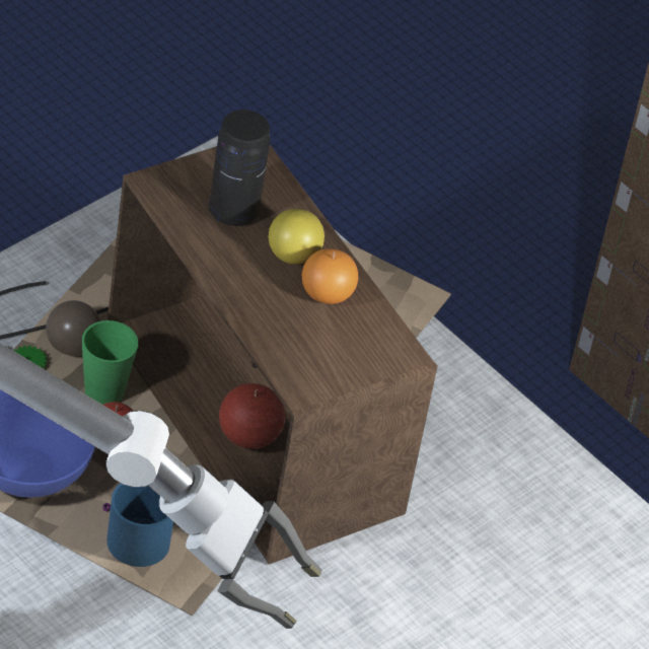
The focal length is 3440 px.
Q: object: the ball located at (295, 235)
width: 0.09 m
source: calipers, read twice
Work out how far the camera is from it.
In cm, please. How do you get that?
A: Physical span: about 9.0 cm (from the question)
Endpoints: (275, 253), (316, 217)
Span in the image = sqrt((316 - 275)^2 + (253 - 217)^2) = 55 px
Depth = focal length * physical span / span in the image = 3440 * 9.0 / 55 = 562.9 cm
